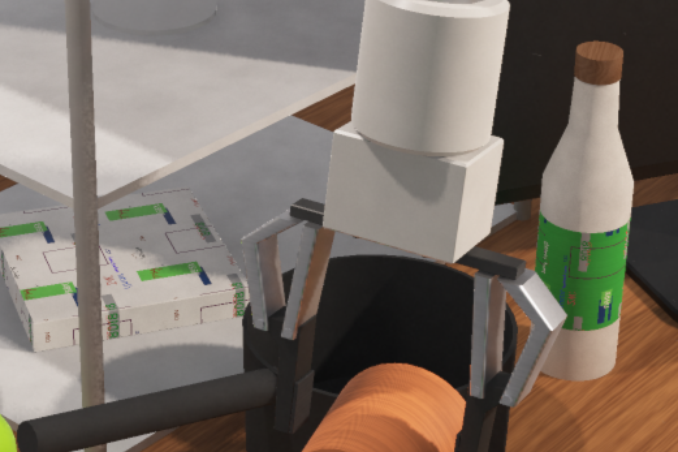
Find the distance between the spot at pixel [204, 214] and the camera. Roughly 1486 millimeters.
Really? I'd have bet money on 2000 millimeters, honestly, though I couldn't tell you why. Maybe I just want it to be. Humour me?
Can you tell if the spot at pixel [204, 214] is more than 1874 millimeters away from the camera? No.
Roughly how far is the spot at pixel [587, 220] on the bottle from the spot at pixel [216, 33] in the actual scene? Roughly 287 millimeters.
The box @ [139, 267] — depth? Roughly 1416 millimeters.
